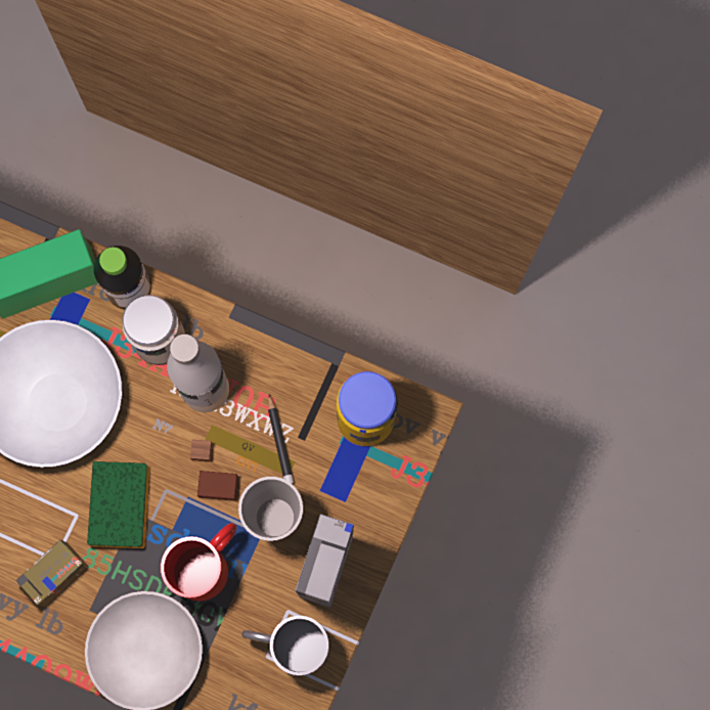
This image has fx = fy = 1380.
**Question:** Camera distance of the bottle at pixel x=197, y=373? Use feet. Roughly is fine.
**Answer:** about 5 ft

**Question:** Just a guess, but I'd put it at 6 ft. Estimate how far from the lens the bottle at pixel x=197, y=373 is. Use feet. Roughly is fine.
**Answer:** about 5 ft

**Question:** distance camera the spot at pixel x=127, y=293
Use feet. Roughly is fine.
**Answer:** about 5 ft

